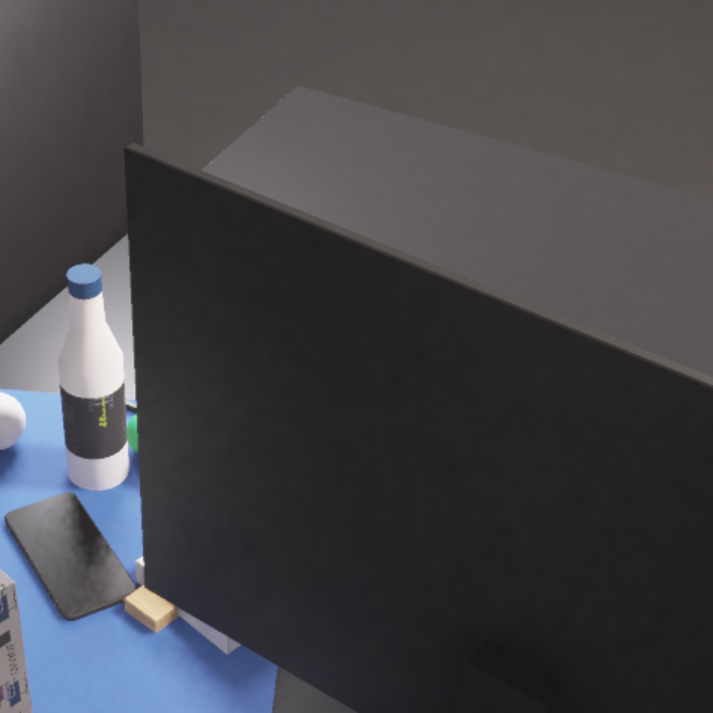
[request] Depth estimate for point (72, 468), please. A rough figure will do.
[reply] 54 inches.
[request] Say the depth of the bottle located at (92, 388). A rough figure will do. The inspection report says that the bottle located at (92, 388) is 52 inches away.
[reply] 52 inches.
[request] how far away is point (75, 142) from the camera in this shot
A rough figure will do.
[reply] 82 inches.
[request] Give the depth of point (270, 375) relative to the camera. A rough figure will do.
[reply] 36 inches.
